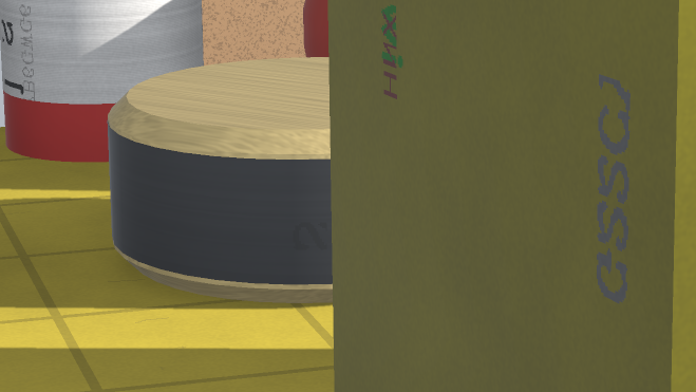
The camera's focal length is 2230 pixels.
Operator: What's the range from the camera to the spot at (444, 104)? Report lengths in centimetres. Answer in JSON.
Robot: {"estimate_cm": 28.5}
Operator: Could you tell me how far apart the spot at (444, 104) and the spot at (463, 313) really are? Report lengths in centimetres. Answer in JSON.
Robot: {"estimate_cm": 2.7}
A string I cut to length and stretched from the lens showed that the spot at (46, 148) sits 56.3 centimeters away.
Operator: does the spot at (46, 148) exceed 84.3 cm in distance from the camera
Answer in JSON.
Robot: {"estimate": false}
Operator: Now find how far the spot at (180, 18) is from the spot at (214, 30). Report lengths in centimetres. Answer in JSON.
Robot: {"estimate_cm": 125.6}
